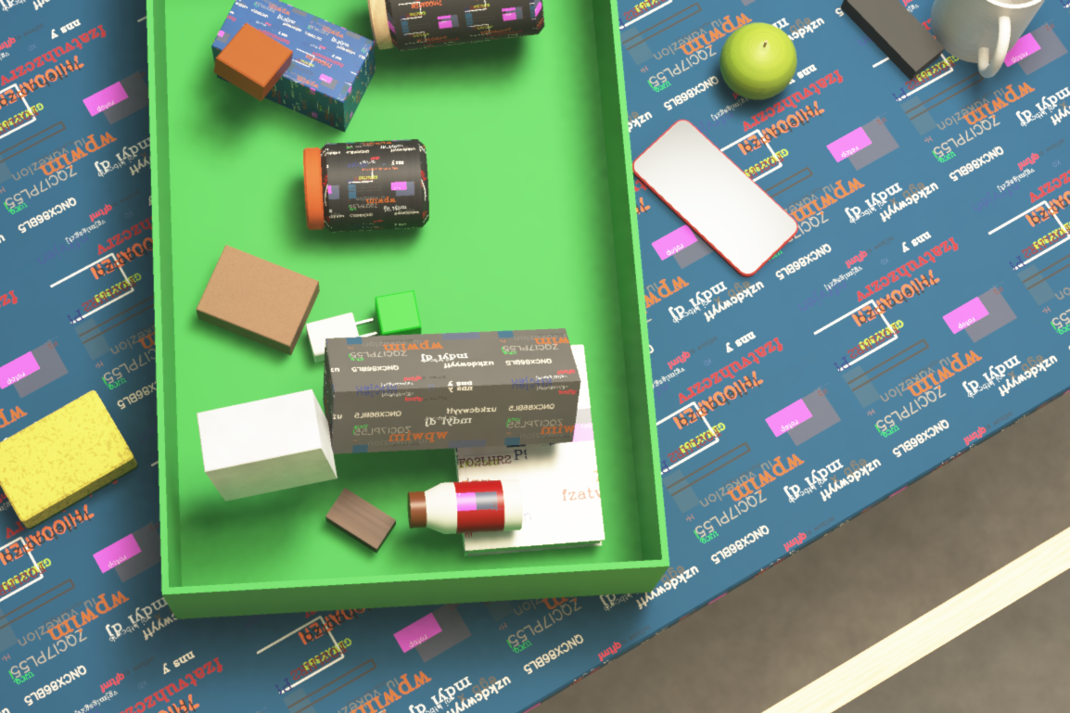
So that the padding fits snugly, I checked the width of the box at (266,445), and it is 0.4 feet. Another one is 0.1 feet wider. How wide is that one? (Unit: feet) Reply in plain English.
It works out to 0.5 feet.

